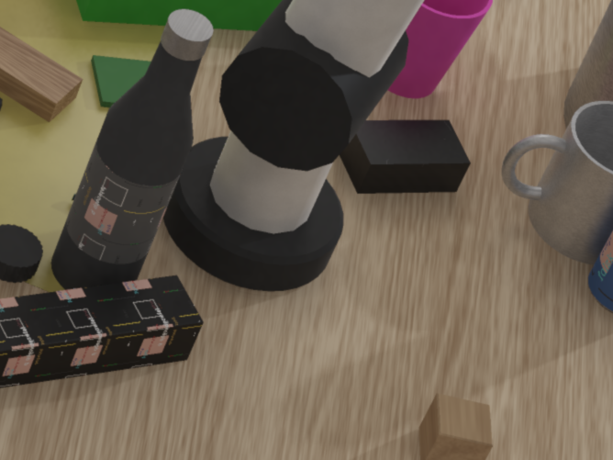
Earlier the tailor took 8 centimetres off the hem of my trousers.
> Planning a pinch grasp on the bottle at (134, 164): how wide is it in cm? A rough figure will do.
6 centimetres
